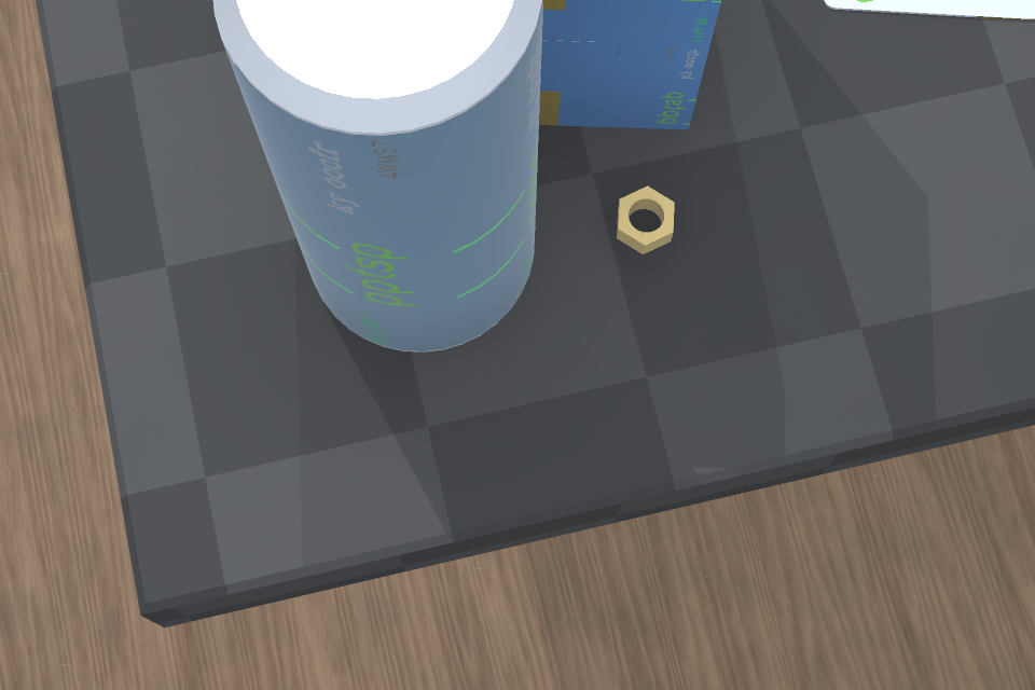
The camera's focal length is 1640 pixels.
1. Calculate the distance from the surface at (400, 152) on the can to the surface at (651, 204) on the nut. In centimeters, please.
13.3
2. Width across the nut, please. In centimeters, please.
1.3
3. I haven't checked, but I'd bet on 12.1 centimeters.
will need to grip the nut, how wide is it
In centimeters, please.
1.3
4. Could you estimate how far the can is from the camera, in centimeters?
26.3
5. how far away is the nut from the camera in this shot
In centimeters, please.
38.6
